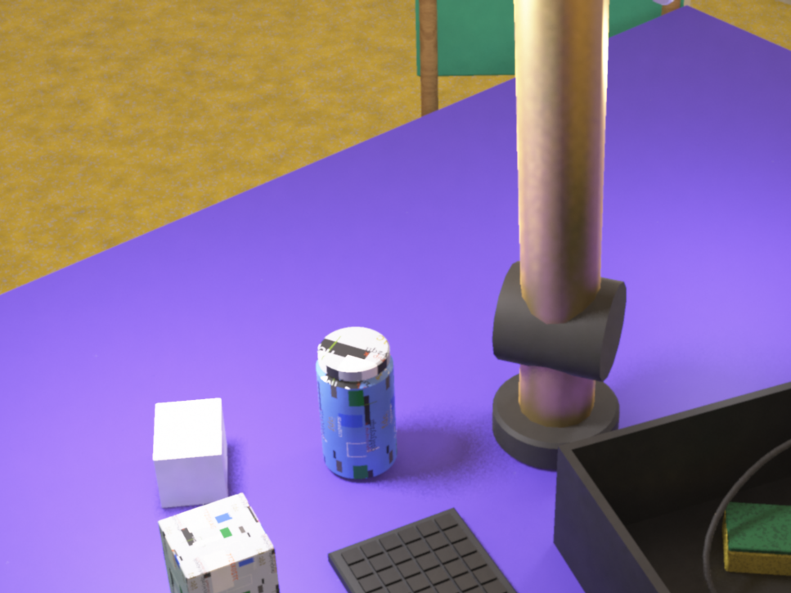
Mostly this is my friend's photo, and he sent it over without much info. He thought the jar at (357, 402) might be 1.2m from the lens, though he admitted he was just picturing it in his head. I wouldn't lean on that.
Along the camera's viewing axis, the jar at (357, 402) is 1.38m out.
